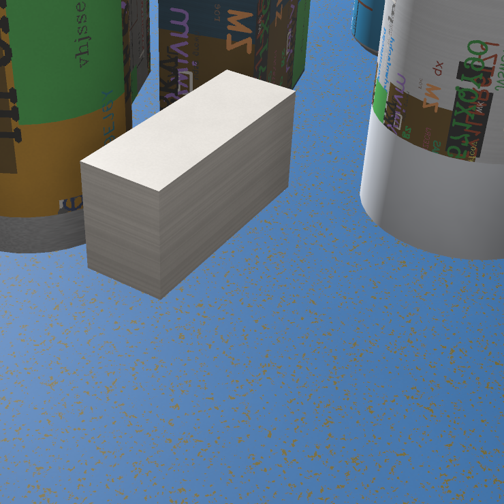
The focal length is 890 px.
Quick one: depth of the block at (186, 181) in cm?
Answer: ~27.8 centimetres
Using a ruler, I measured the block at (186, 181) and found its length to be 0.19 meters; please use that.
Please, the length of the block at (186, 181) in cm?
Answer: 19 centimetres
